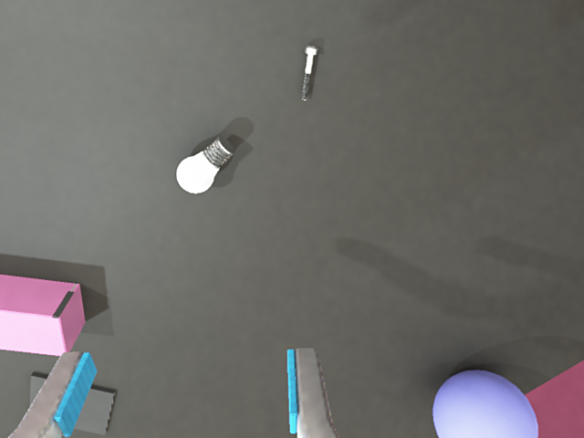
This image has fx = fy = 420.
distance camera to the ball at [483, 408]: 0.28 m.
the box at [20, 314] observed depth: 0.248 m.
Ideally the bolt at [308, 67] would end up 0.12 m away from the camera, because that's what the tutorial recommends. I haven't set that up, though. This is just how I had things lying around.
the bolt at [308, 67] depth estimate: 0.197 m.
